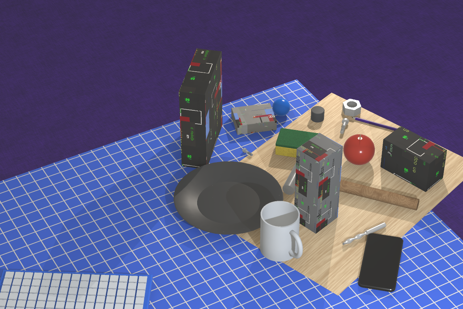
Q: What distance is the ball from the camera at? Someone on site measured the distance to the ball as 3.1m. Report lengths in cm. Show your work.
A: Depth ≈ 310.0 cm (your figure)
No estimate is needed, so the answer is 310.0 cm.
